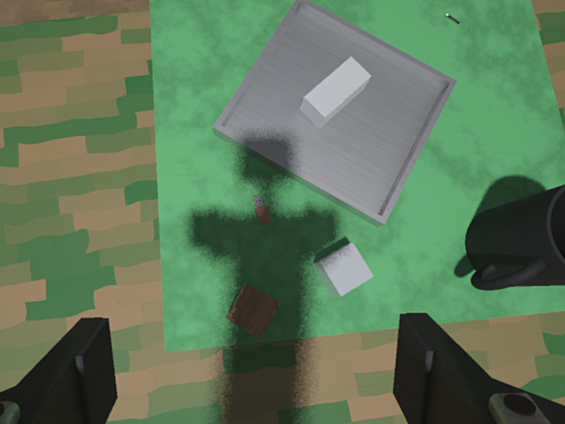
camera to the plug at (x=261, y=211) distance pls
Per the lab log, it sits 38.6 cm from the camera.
38.6 cm
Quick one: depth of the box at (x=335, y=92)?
39.7 cm
